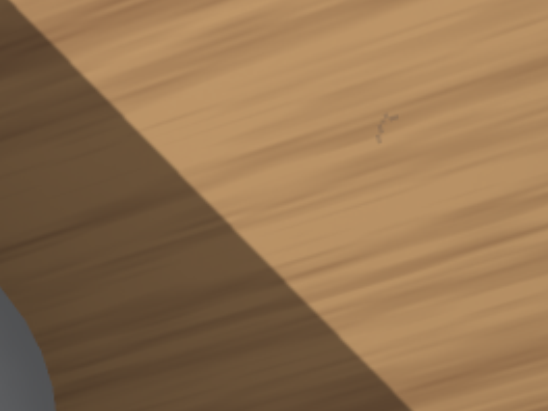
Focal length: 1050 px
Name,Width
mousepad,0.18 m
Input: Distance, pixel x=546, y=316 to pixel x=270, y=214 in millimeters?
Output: A string stretched from pixel x=546, y=316 to pixel x=270, y=214 would measure 40 mm.
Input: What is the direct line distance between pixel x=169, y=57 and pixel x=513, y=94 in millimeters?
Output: The direct distance between pixel x=169, y=57 and pixel x=513, y=94 works out to 45 mm.
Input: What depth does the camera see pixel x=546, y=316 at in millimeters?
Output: Seen from the camera, pixel x=546, y=316 lies at a depth of 144 mm.
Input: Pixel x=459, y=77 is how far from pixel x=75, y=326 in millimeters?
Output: As the crow flies, pixel x=75, y=326 to pixel x=459, y=77 is 63 mm.
